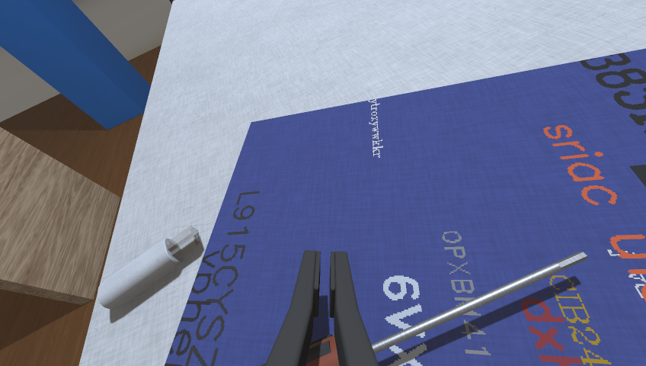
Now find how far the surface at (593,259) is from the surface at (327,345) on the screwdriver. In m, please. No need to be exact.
0.1
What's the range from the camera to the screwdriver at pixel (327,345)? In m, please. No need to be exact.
0.09
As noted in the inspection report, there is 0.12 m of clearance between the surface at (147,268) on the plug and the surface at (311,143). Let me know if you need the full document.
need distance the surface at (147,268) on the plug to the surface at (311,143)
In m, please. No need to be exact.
0.12
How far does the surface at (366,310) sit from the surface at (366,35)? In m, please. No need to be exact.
0.24
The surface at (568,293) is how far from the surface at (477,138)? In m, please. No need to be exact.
0.08
